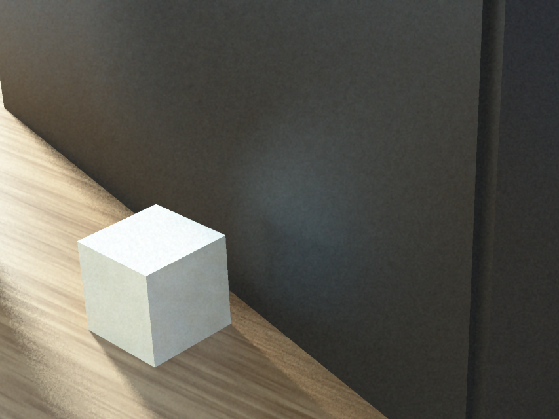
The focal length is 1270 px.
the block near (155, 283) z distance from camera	57 cm
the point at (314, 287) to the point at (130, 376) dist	9.4 cm
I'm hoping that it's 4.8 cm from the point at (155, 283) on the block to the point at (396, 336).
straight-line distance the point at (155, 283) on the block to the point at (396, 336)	11.6 cm
